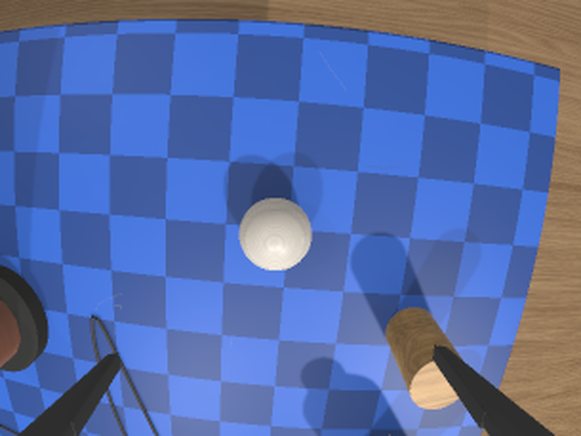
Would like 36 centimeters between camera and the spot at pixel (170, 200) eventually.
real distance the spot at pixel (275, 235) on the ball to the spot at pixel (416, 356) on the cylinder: 11 centimeters
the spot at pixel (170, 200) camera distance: 26 centimeters
